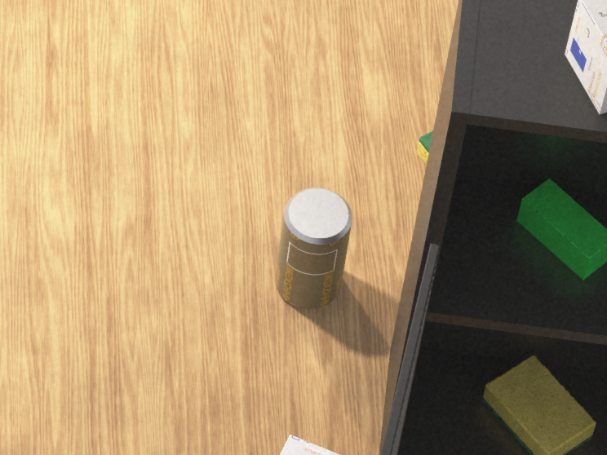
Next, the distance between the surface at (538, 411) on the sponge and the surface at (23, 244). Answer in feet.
Approximately 1.8ft
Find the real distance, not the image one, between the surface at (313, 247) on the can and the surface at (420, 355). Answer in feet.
Approximately 0.5ft
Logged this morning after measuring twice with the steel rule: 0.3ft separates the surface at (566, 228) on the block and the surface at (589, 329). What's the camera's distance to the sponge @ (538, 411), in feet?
Approximately 10.1ft
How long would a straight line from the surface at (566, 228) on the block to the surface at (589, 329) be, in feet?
0.3ft
